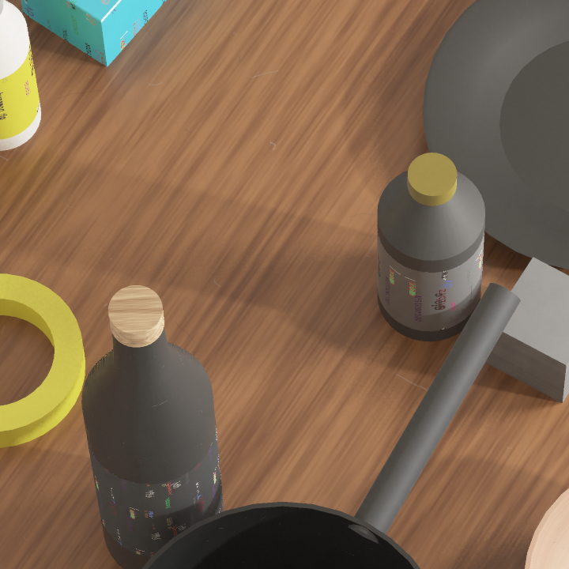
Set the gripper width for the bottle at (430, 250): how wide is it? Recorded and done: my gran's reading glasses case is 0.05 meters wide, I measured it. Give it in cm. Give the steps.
Depth ~ 225.7 cm
Edges: (377, 246), (483, 246)
Span in the image = 483 - 377 = 106 px
Focal length ~ 3640 px
Physical span = depth * span in the image / focal length = 225.7 * 106 / 3640 = 6.6 cm
